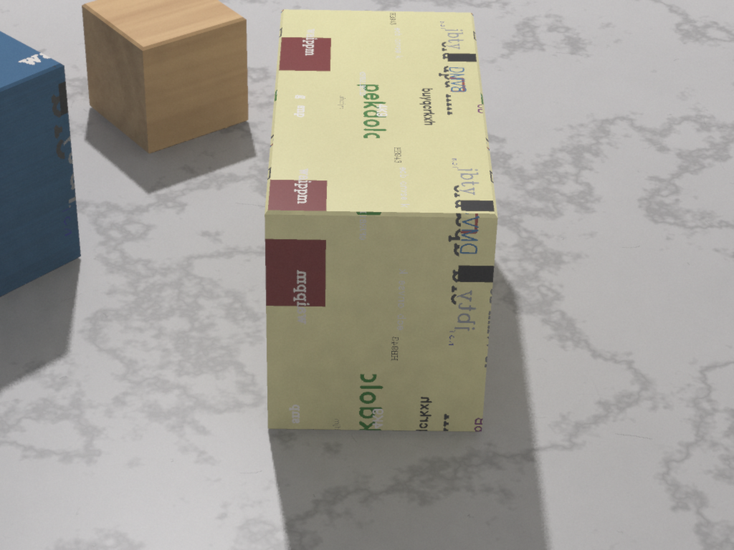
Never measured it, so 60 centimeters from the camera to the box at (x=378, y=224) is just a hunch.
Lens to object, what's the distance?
45.3 centimeters
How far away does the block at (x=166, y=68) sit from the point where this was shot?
60.1 centimeters
